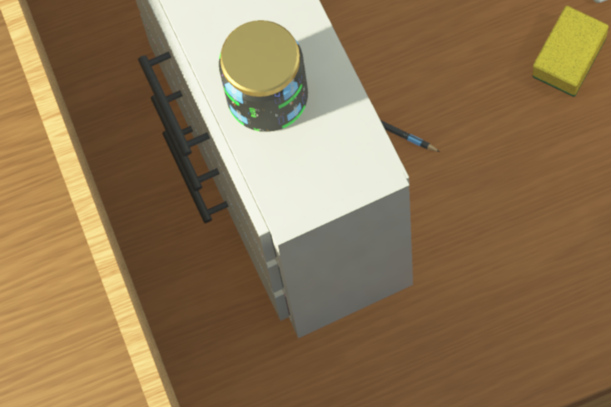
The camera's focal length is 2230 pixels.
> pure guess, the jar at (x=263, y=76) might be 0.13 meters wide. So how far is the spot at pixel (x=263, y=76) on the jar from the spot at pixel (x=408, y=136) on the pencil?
approximately 0.51 meters
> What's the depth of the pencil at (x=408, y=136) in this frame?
approximately 2.81 meters
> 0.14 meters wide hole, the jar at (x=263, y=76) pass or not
yep
